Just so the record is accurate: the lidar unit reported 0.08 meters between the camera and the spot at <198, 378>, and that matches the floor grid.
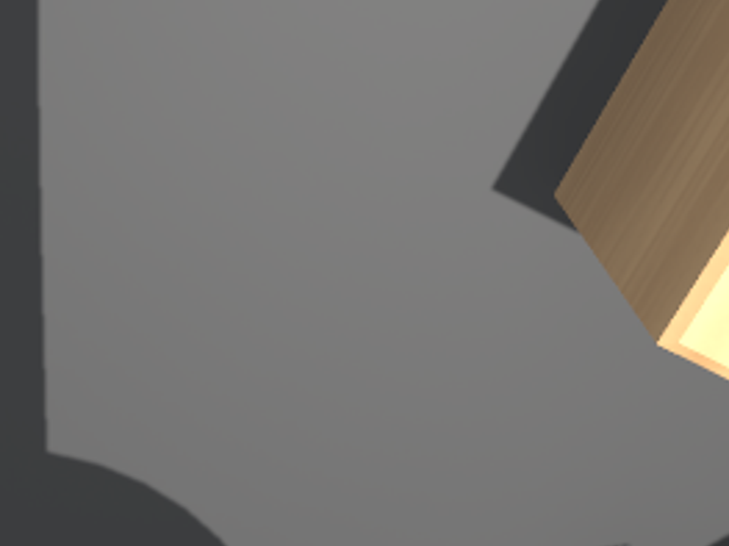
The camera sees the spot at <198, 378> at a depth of 0.08 meters.
